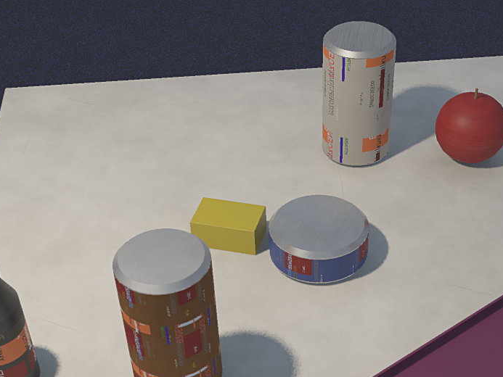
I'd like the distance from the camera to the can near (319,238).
Roughly 76.6 cm
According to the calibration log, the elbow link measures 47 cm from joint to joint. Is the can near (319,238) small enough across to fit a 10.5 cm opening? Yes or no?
Yes
